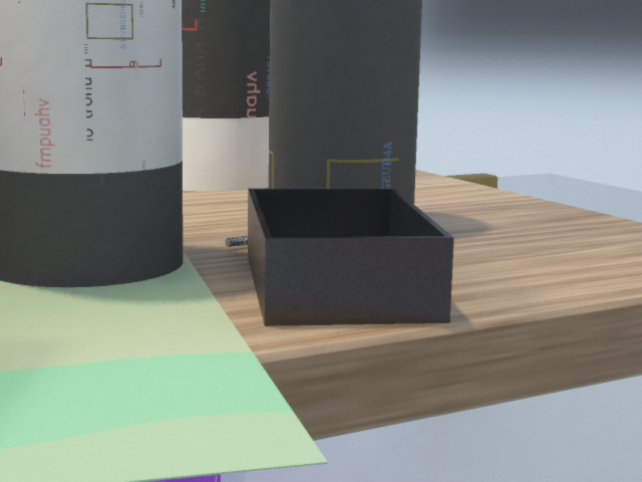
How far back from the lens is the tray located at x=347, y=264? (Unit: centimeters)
32.5 cm

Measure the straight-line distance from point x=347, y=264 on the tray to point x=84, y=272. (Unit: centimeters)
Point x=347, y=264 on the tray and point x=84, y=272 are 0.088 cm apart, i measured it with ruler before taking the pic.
0.088 cm can't be right. It looks like about 9.9 cm.

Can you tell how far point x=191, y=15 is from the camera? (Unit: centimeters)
55.6 cm

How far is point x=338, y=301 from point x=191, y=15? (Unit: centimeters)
27.8 cm

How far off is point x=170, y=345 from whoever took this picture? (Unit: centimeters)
30.3 cm

